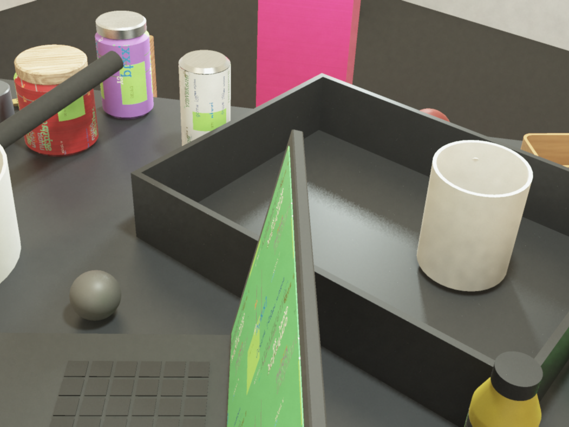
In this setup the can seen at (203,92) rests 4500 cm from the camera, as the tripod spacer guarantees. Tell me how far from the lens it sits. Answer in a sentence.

It looks closer to 78.8 cm, so I'd double-check that 4500 cm.

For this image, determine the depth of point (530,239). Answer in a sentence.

Its depth is about 78.5 cm.

